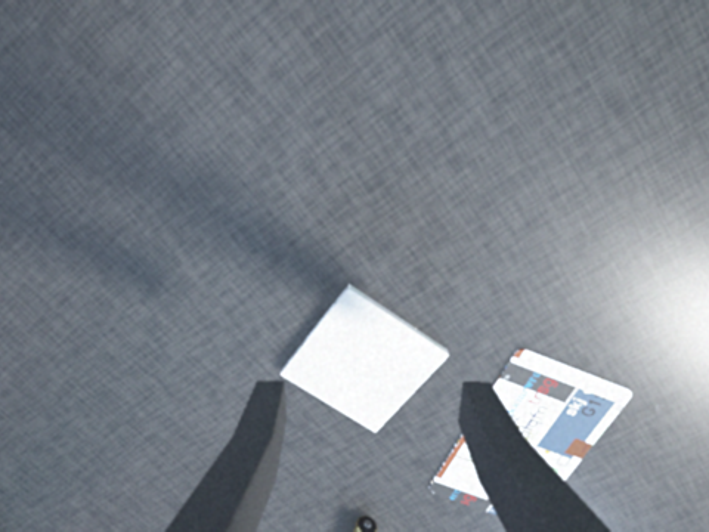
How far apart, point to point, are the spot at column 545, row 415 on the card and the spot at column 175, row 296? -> Measured point to point, the spot at column 545, row 415 on the card and the spot at column 175, row 296 are 16.5 centimeters apart.
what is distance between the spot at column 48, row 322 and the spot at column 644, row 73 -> Taking depth into account, the spot at column 48, row 322 and the spot at column 644, row 73 are 24.3 centimeters apart.
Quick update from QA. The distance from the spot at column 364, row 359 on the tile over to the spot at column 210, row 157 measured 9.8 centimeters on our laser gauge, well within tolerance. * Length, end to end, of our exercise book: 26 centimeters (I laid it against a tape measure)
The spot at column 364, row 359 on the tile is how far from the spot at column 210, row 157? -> A straight line from the spot at column 364, row 359 on the tile to the spot at column 210, row 157 would be 9.8 centimeters long.
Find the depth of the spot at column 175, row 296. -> In camera coordinates, the spot at column 175, row 296 has a depth of 18.2 centimeters.
